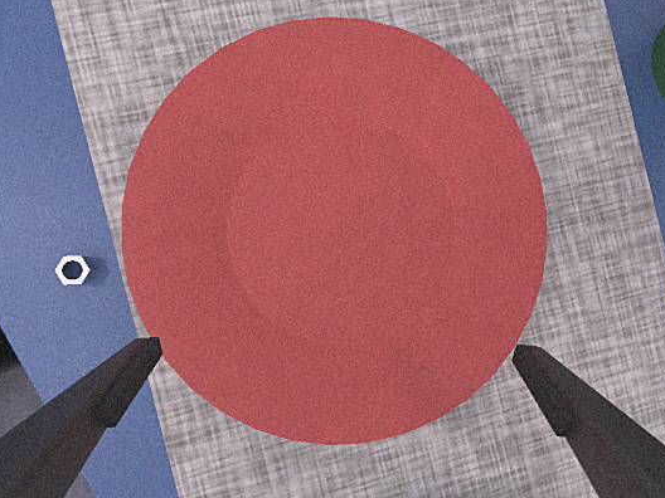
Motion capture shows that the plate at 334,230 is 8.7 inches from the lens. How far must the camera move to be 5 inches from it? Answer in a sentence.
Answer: That would be 3.7 inches.
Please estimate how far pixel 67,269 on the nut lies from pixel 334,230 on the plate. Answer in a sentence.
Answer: The segment joining pixel 67,269 on the nut and pixel 334,230 on the plate has a length of 6.1 inches.
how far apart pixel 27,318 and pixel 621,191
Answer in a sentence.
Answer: Pixel 27,318 and pixel 621,191 are 15.1 inches apart.
